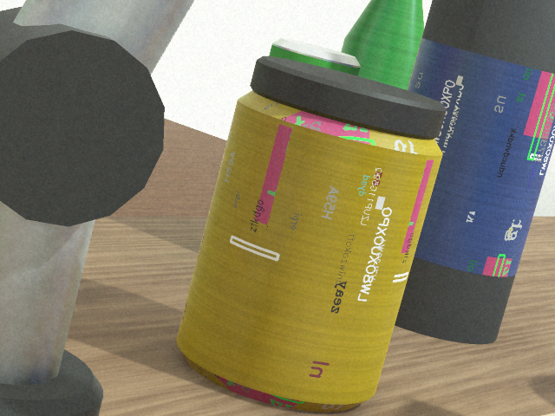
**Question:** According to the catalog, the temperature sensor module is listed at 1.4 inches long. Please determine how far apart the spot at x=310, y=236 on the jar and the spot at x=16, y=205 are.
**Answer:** 7.1 inches.

